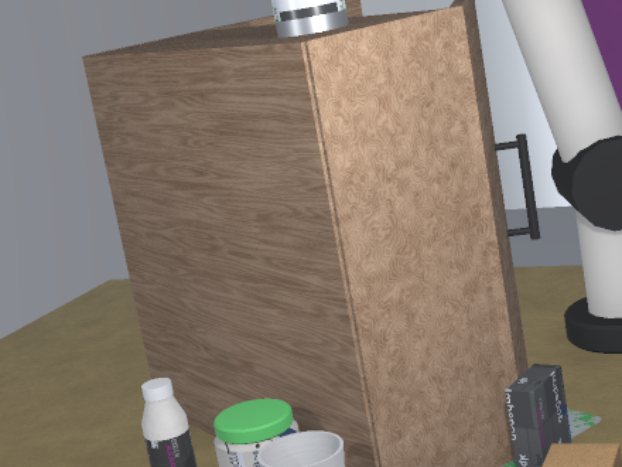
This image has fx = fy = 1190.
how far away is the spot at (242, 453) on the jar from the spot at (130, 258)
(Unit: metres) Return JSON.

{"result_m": 0.402}

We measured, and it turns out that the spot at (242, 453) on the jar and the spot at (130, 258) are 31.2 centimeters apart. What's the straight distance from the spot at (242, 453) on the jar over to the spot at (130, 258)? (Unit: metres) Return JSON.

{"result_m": 0.312}

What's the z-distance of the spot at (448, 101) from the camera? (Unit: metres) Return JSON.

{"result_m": 0.845}

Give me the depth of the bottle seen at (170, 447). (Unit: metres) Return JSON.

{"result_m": 0.918}

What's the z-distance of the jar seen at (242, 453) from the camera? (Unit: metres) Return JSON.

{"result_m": 0.855}

